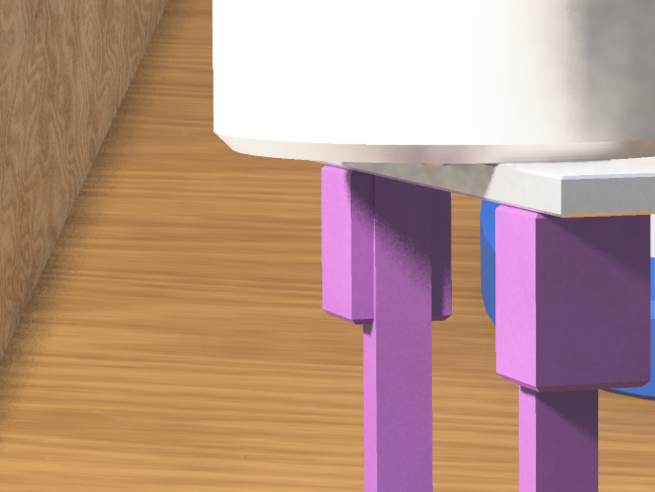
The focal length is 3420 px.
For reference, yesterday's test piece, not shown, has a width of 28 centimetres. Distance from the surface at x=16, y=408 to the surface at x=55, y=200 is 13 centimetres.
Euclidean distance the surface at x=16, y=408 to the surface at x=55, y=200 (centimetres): 13
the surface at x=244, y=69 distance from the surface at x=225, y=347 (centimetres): 65.3
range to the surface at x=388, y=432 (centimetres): 70
